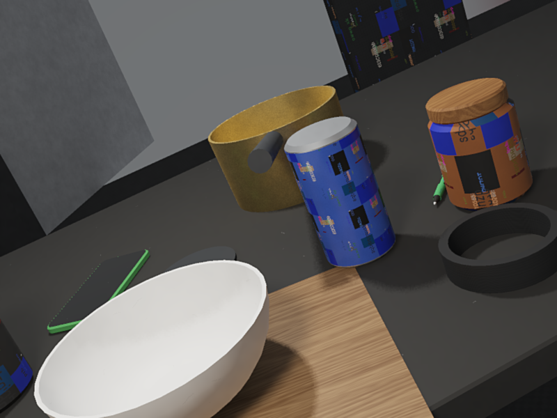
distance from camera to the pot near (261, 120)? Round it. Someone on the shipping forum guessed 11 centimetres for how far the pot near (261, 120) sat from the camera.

88 centimetres

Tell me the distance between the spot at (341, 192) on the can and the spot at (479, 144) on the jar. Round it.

13 centimetres

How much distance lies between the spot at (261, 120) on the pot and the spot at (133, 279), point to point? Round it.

29 centimetres

